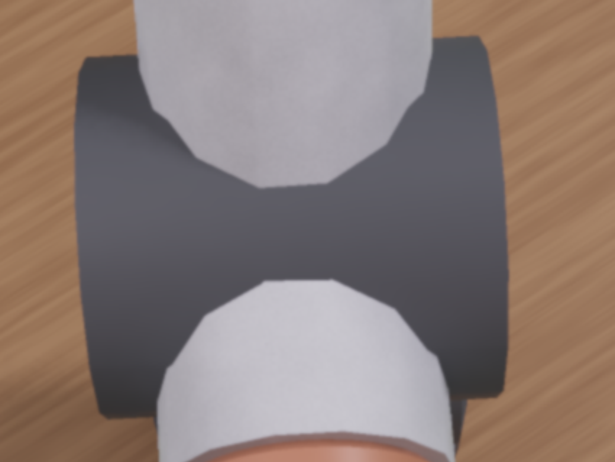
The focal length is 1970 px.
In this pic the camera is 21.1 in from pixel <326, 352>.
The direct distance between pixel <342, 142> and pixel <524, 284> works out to 16.6 in.
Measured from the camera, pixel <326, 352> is 21.1 in away.
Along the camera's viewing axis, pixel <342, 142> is 21.3 in out.
